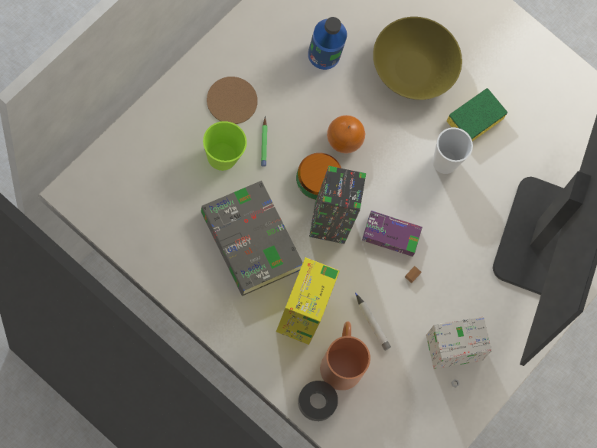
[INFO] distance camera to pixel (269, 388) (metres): 2.78
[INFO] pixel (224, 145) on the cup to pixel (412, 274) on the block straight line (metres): 0.43
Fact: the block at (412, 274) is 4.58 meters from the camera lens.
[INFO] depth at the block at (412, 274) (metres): 4.58
